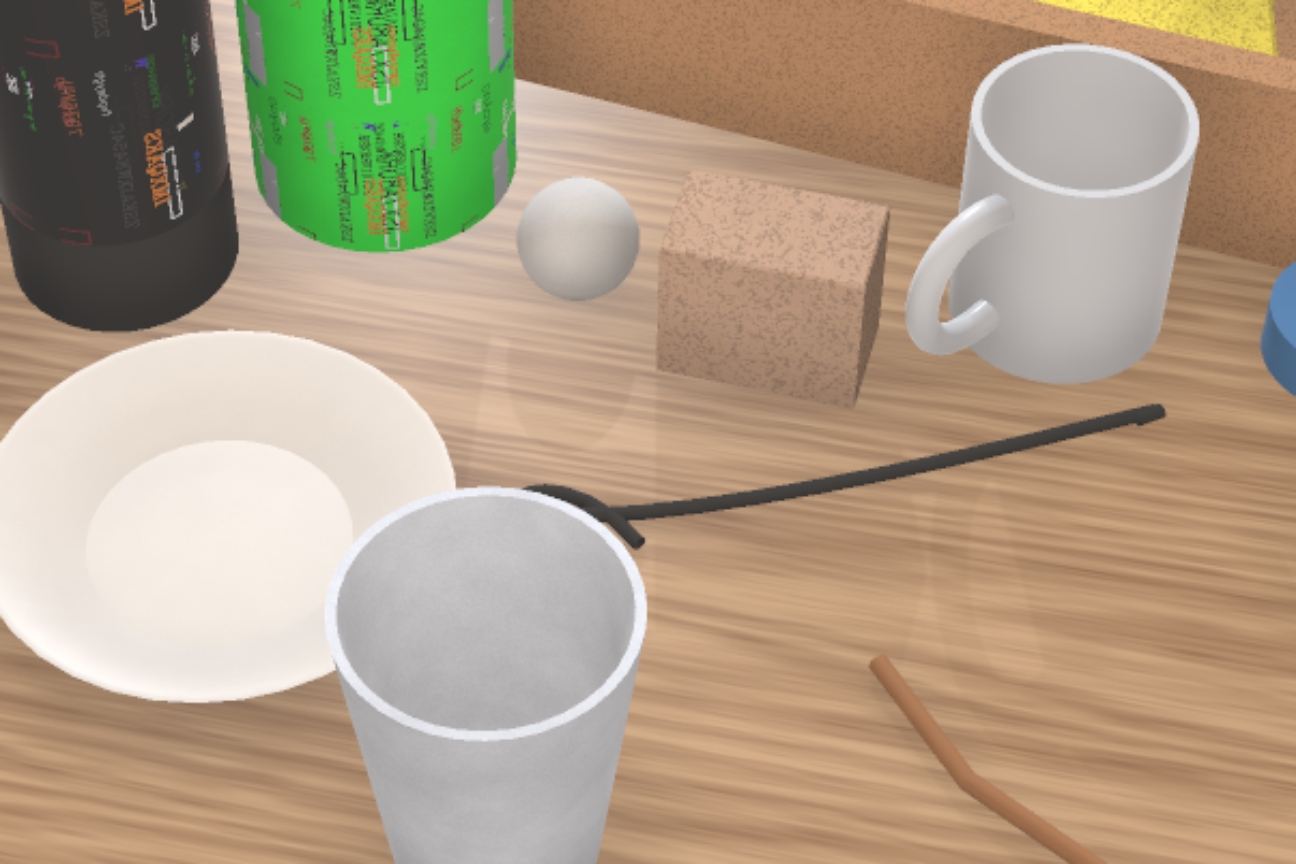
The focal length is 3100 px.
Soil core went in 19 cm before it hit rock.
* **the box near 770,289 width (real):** 7 cm
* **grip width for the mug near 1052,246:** 7 cm
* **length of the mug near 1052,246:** 10 cm
